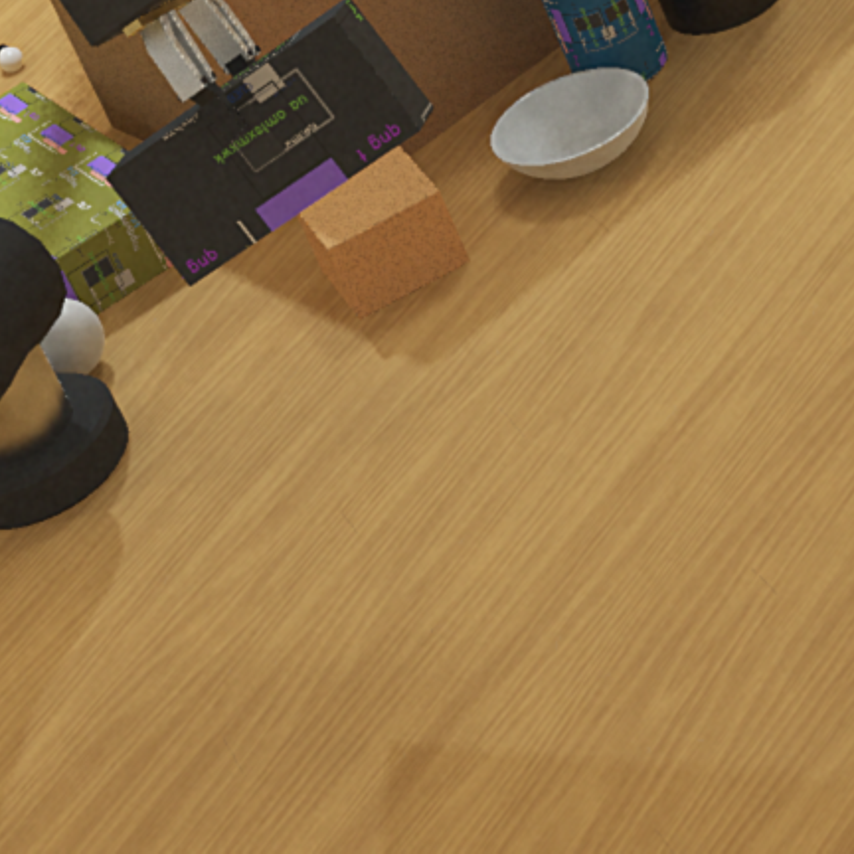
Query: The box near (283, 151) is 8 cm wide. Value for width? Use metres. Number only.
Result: 0.08
